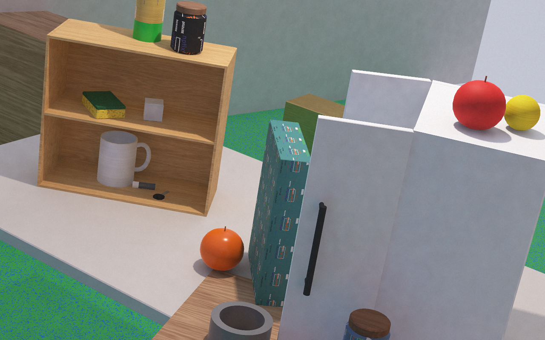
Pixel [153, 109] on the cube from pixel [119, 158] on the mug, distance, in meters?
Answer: 0.14
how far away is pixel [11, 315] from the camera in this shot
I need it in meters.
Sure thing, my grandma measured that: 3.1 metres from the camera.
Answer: 3.1
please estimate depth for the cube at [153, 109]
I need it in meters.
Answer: 1.96
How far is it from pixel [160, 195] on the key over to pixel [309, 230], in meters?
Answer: 0.63
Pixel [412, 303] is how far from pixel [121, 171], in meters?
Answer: 0.79
